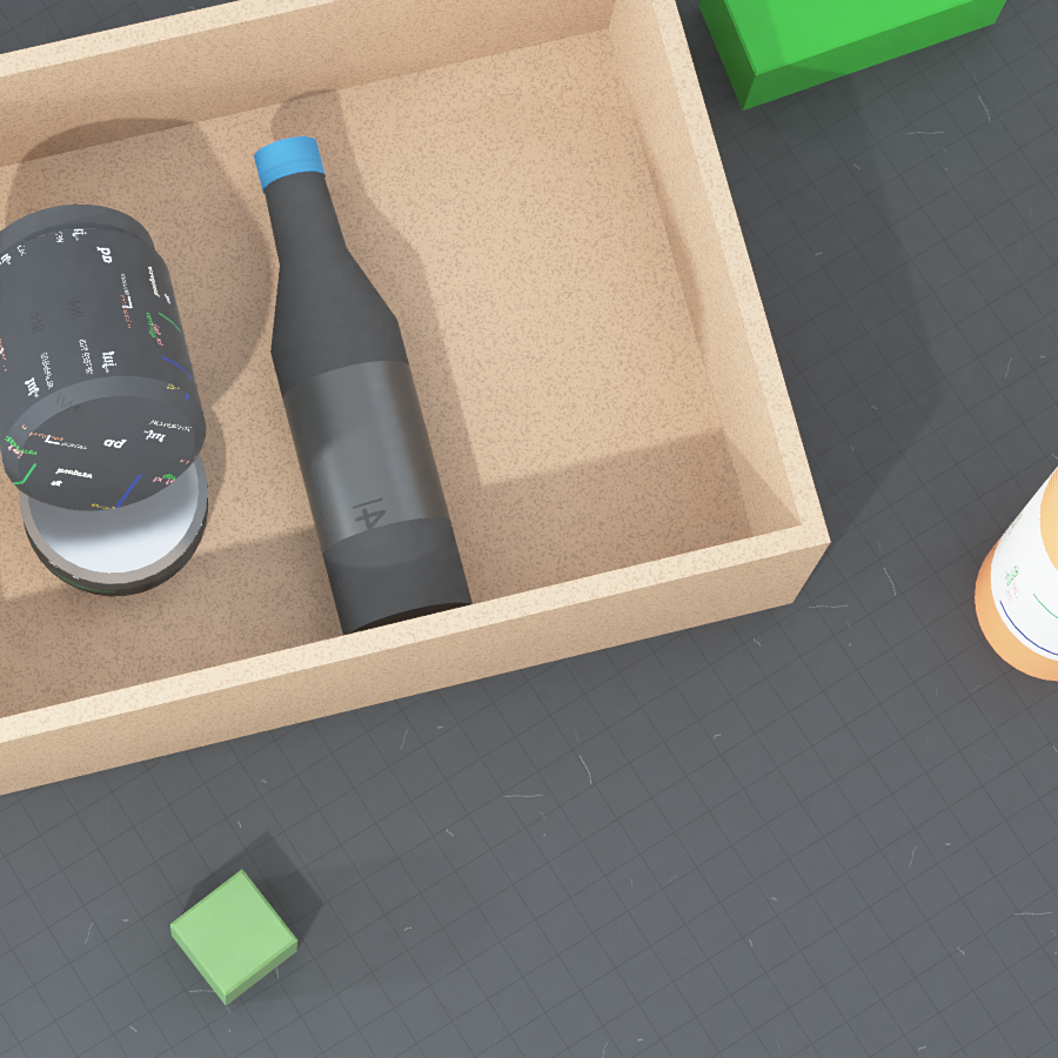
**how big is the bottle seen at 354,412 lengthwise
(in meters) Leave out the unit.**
0.23

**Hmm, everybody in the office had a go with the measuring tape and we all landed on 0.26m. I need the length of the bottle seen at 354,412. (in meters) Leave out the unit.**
0.26

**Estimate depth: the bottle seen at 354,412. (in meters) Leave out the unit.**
1.94

